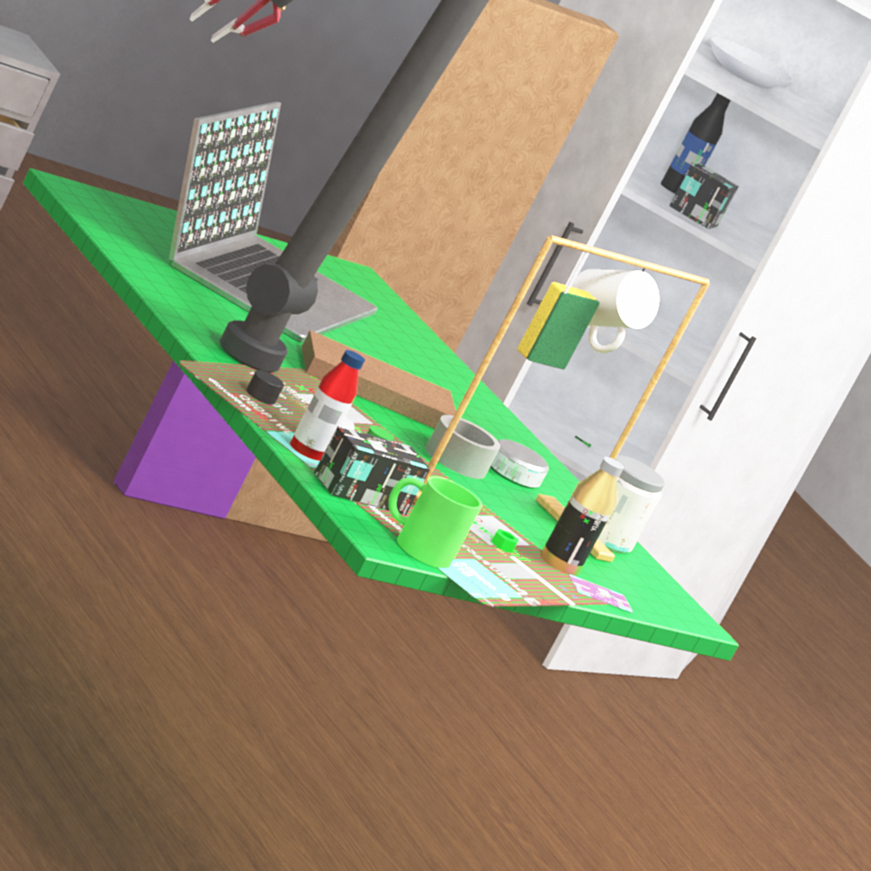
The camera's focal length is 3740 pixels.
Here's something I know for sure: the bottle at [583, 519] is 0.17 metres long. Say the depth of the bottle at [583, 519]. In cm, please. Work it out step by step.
Physical size ≈ 17.0 cm (as stated)
Edge pixels: (556, 569), (615, 460)
Apparent size = sqrt((615 - 556)^2 + (569 - 460)^2) = 124 px
Depth = focal length * physical size / apparent size = 3740 * 17.0 / 124 = 512.7 cm
